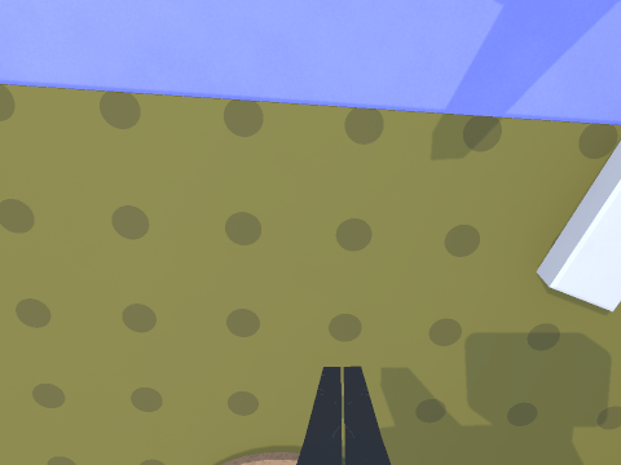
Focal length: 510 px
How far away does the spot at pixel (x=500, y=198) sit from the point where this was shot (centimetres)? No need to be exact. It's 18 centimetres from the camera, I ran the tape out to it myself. 18 centimetres
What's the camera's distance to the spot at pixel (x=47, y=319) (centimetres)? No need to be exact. about 20 centimetres
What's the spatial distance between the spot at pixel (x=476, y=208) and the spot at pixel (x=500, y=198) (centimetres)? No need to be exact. about 1 centimetre
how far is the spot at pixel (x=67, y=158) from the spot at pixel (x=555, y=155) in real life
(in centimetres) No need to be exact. about 17 centimetres
